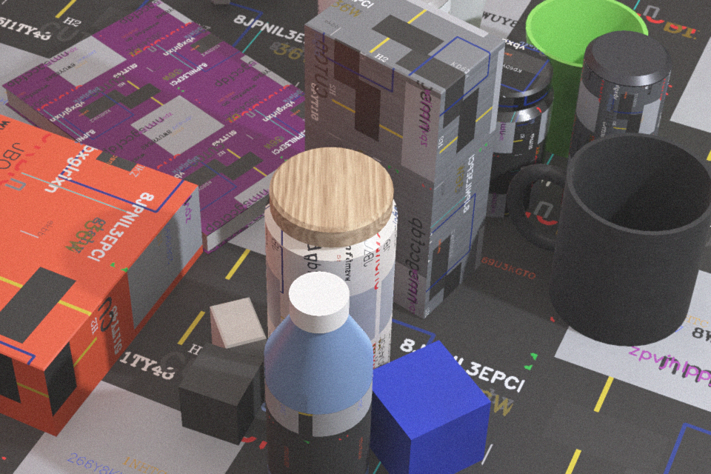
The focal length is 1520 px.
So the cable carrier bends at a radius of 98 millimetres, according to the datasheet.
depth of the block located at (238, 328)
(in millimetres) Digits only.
888

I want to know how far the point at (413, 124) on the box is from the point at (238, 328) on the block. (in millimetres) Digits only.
160

